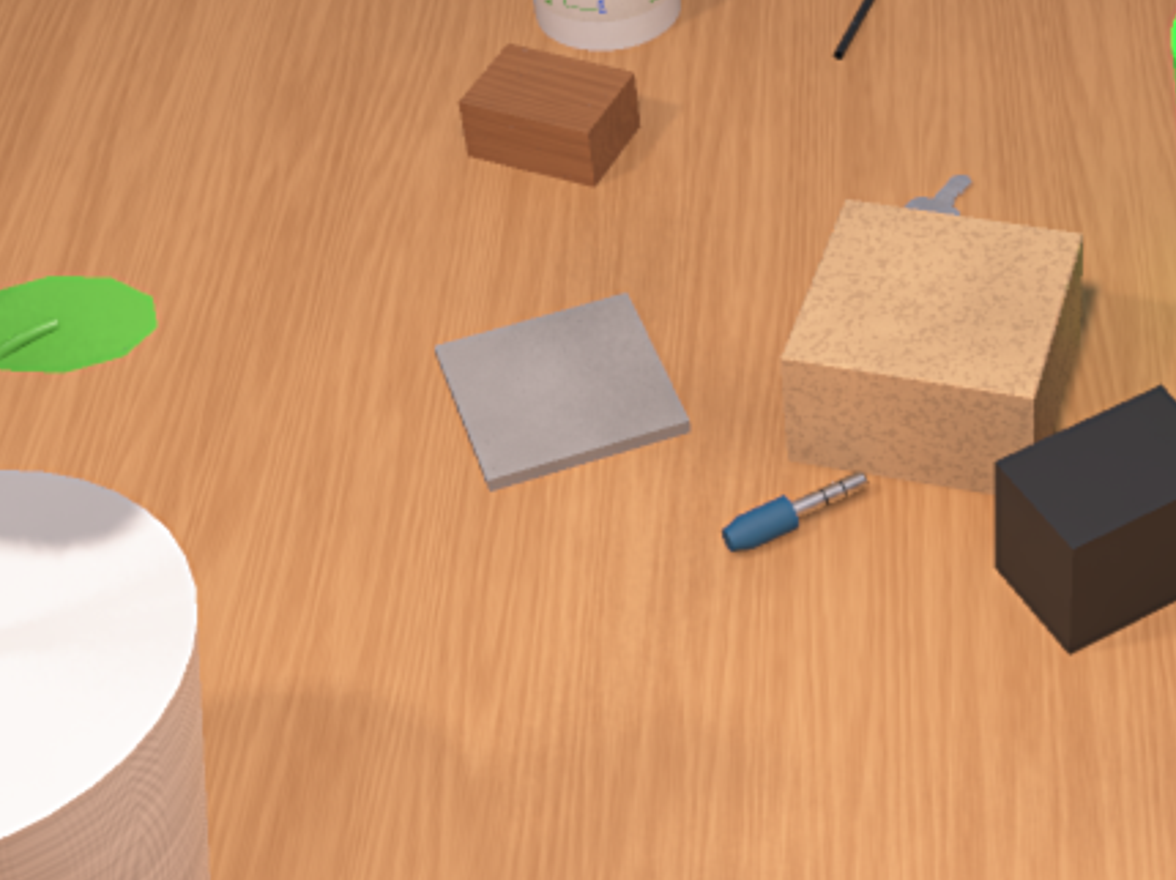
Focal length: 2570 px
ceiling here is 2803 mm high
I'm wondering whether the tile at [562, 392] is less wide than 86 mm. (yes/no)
yes

